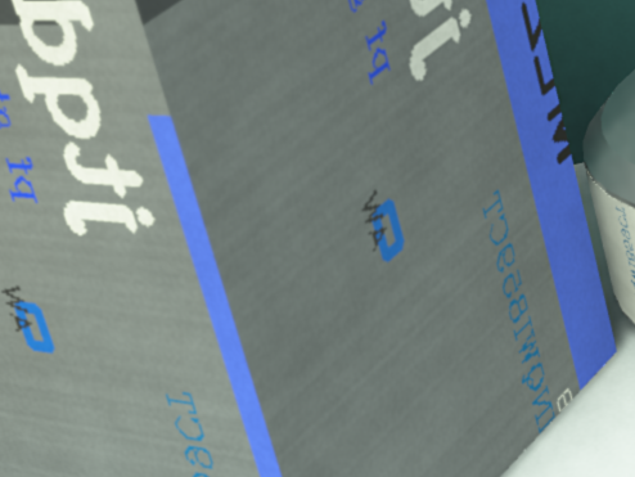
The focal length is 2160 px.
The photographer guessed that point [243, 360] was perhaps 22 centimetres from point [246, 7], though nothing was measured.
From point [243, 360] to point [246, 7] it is 4.8 centimetres.
